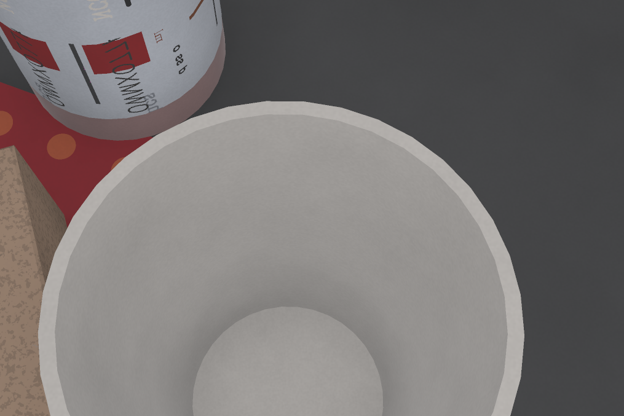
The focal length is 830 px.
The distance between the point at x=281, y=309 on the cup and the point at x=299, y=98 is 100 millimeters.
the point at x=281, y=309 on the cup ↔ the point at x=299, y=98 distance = 100 millimeters
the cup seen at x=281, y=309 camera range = 332 millimeters
